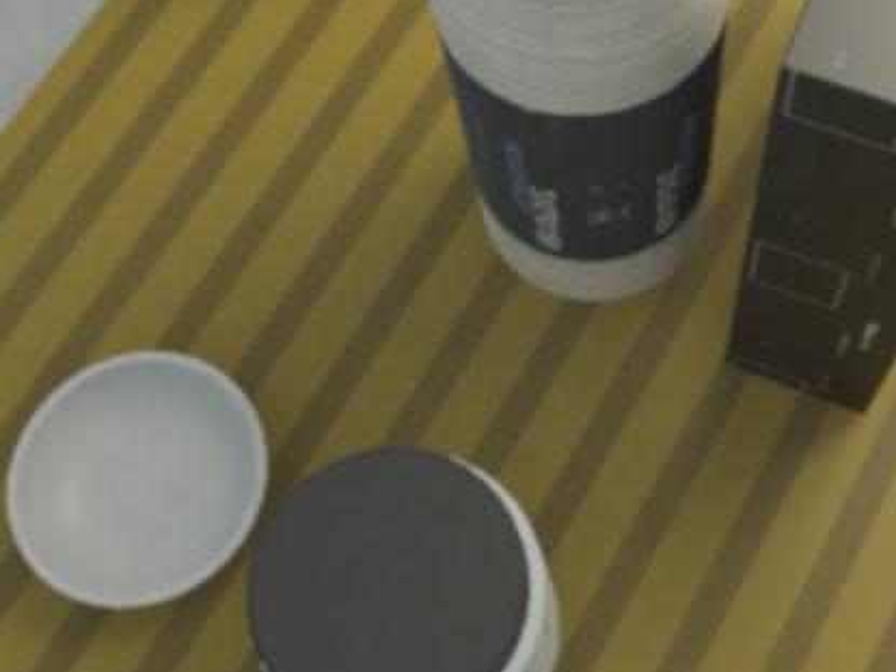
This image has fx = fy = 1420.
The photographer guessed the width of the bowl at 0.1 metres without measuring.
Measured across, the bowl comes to 0.089 metres.
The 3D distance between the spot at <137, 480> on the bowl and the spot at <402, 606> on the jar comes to 0.171 metres.
